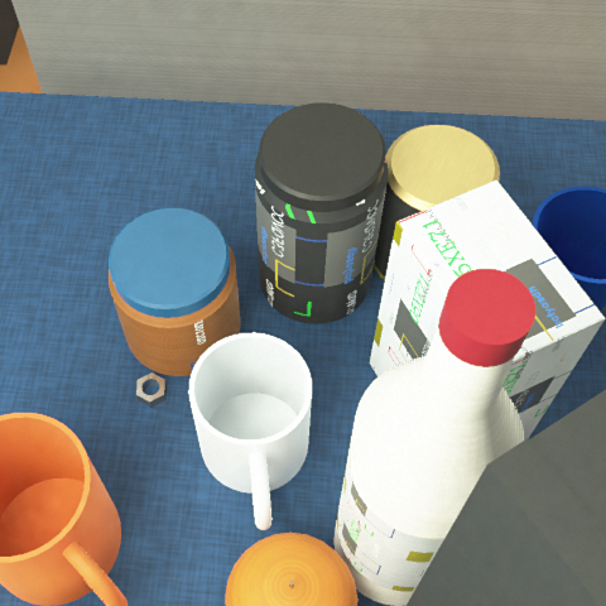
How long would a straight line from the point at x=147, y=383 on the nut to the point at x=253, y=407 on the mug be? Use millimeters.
~76 mm.
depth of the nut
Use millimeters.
~619 mm.
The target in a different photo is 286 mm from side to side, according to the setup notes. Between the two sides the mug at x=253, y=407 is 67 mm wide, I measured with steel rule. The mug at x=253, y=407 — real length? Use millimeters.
~107 mm.
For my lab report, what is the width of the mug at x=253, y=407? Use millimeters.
67 mm.
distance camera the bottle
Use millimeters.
~360 mm.
